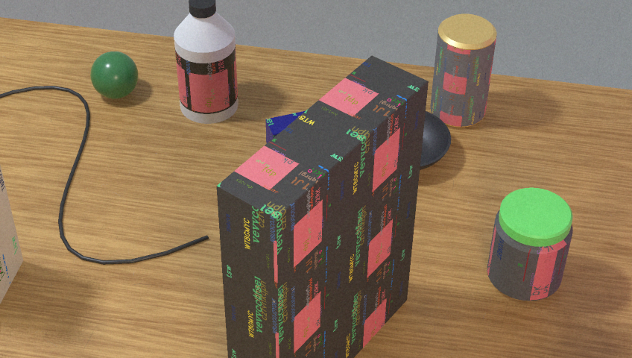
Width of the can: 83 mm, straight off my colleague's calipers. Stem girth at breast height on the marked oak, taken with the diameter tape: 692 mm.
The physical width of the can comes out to 83 mm.
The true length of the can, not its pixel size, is 172 mm.
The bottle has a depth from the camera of 1711 mm.
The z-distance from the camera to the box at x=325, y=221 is 1217 mm.
